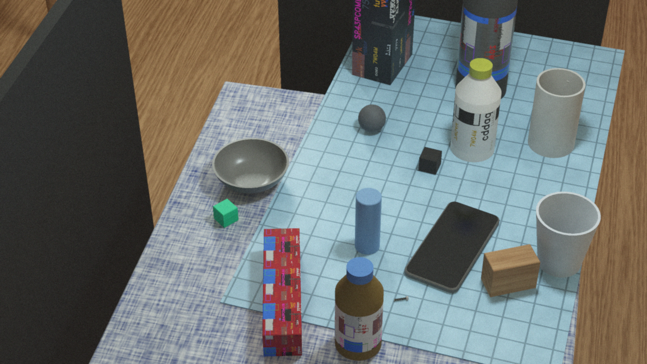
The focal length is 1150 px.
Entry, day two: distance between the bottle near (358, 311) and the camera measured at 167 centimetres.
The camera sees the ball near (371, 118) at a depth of 211 centimetres.
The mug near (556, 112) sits 202 centimetres from the camera.
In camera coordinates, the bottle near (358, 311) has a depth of 167 centimetres.
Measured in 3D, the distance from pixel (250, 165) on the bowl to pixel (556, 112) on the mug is 55 centimetres.
